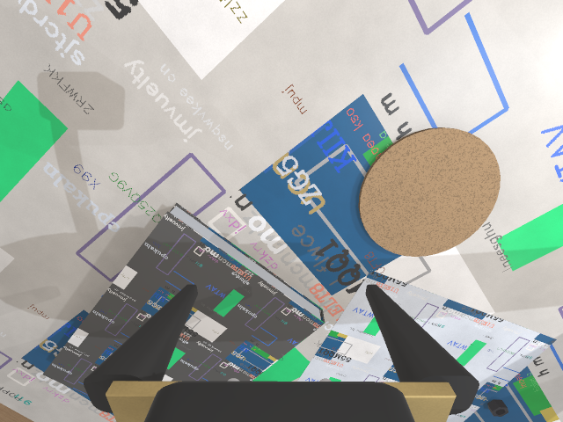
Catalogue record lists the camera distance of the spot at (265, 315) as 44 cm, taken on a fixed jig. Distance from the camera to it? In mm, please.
440 mm
